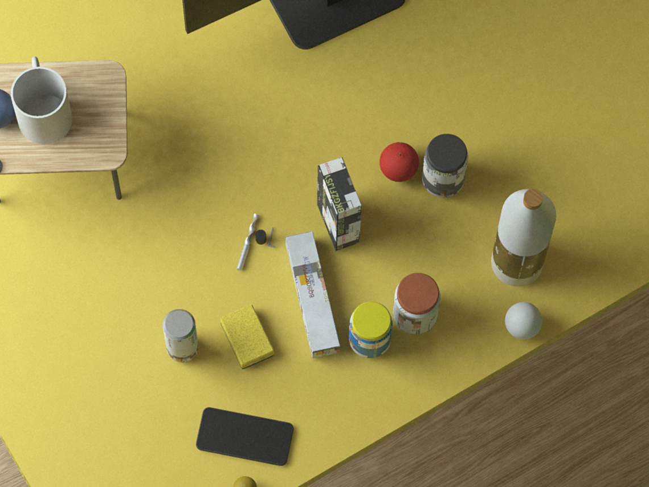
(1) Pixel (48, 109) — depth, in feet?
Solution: 13.6 feet
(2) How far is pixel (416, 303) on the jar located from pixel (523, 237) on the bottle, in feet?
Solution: 0.7 feet
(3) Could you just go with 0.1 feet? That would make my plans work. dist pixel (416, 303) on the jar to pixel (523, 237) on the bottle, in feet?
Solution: 0.7 feet
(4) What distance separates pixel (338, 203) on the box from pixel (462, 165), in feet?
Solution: 0.8 feet
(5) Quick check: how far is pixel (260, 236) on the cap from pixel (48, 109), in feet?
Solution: 1.4 feet
